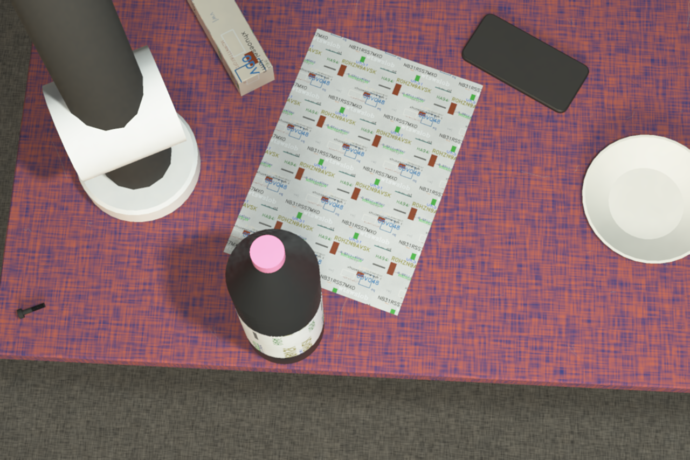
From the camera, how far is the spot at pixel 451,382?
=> Approx. 2.07 m
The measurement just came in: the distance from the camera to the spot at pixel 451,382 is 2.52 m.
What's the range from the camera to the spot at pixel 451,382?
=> 2.52 m
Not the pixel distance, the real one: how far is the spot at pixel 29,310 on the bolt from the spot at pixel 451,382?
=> Approx. 1.13 m
